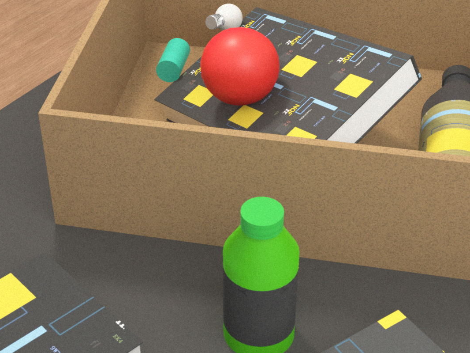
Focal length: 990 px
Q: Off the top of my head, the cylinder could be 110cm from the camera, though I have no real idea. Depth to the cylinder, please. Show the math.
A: Physical size ~ 2.3 cm
Edges: (162, 55), (184, 65)
Apparent size = sqrt((184 - 162)**2 + (65 - 55)**2) = 24 px
Distance from the camera = focal length * physical size / apparent size = 990 * 2.3 / 24 = 94.9 cm
